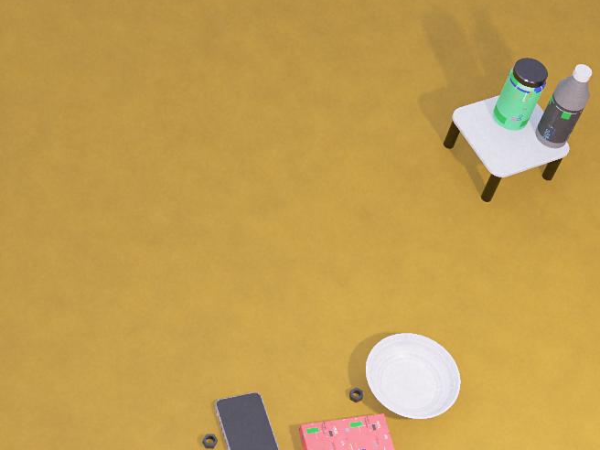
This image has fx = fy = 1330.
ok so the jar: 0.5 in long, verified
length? I think there's been a mix-up: it looks like 0.5 feet, not 0.5 in.
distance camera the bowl 7 feet
